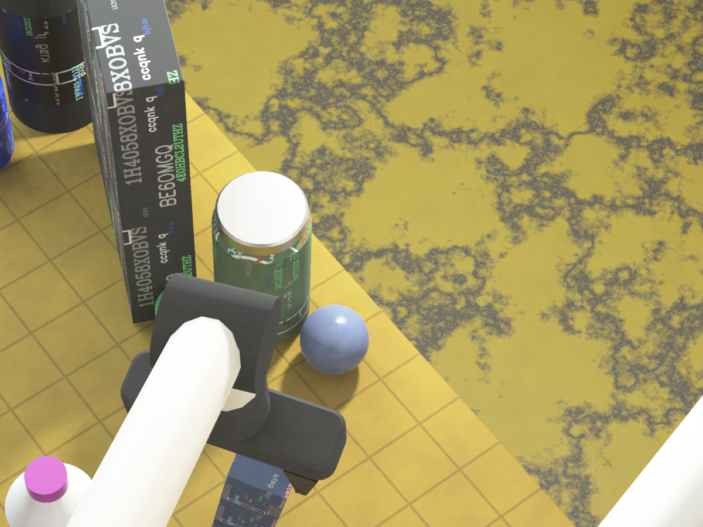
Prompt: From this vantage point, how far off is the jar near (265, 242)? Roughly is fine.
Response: Approximately 147 centimeters

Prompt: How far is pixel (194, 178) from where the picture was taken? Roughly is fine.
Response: Approximately 168 centimeters

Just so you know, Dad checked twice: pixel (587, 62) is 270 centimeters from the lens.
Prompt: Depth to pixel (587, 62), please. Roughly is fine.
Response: 270 centimeters

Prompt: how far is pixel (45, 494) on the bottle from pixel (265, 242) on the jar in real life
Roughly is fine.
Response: Approximately 26 centimeters

